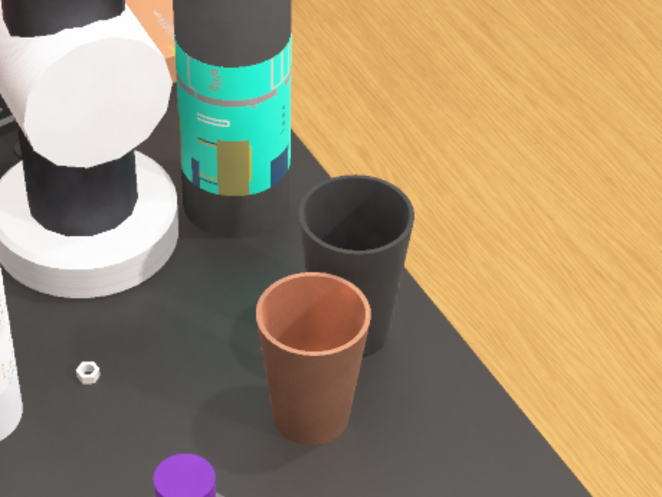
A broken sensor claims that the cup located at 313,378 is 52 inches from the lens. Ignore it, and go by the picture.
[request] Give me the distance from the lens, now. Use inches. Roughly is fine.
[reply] 40 inches.
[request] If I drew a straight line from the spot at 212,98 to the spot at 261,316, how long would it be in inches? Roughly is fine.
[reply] 7 inches.
